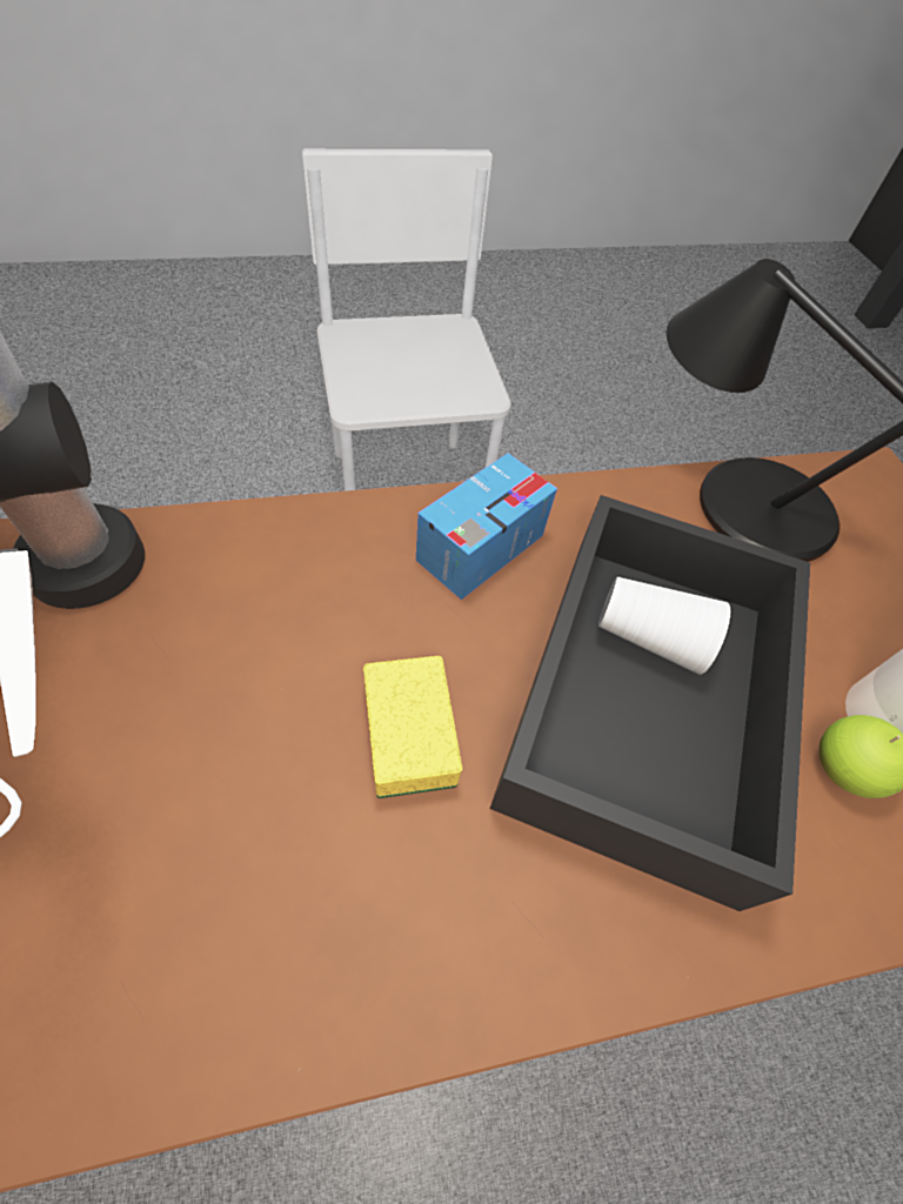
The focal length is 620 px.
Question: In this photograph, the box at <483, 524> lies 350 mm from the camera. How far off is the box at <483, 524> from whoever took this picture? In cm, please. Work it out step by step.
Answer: Distance from the camera = 35.0 cm (your figure)
No estimate is needed, so the answer is 35.0 cm.
